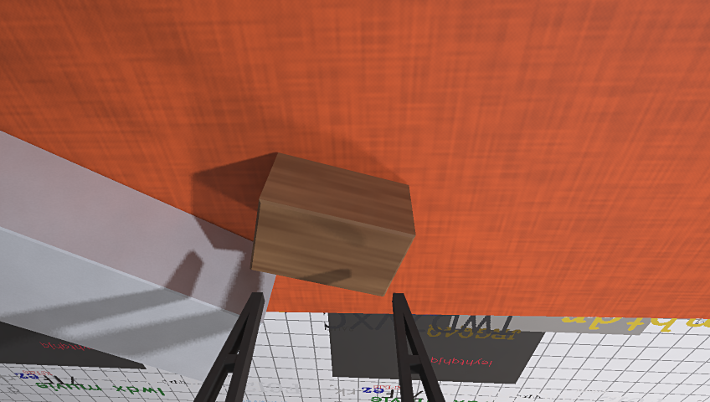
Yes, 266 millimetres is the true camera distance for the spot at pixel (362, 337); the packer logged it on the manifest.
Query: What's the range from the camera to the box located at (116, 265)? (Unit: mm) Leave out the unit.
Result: 156
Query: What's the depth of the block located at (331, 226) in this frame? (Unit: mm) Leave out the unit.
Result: 146
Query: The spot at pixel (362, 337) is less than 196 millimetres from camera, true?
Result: nope
